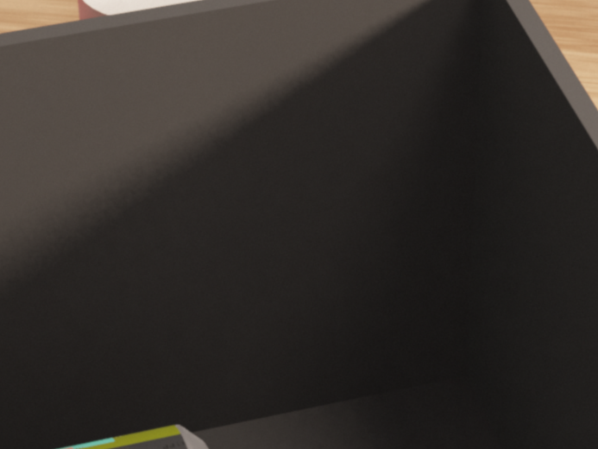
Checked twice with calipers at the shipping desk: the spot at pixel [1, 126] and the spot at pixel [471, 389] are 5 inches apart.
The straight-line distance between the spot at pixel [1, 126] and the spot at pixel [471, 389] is 5 inches.
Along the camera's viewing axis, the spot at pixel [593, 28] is 23.8 inches out.
